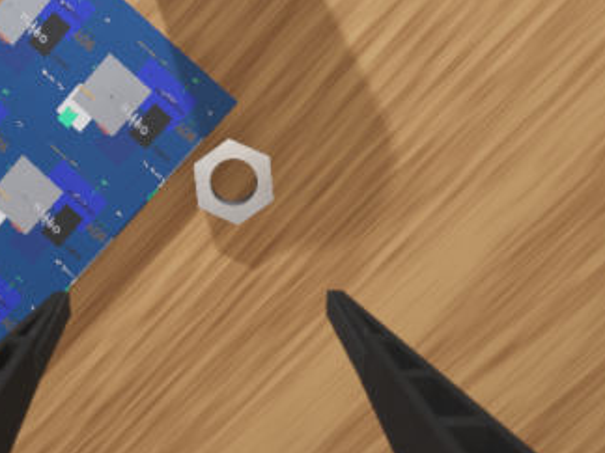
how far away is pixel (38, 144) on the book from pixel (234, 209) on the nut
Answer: roughly 10.8 centimeters
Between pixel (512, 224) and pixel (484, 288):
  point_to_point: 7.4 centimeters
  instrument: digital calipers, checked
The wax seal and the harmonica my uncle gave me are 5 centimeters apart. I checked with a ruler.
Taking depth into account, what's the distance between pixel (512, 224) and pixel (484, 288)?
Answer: 7.4 centimeters
